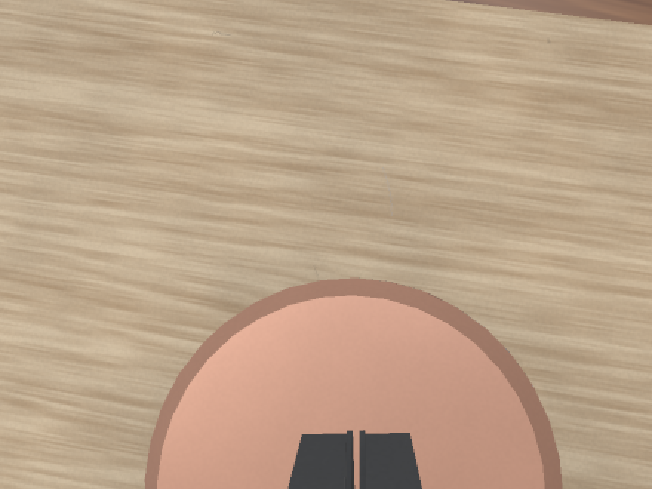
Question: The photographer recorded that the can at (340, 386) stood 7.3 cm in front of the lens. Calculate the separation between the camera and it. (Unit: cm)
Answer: 7.3 cm

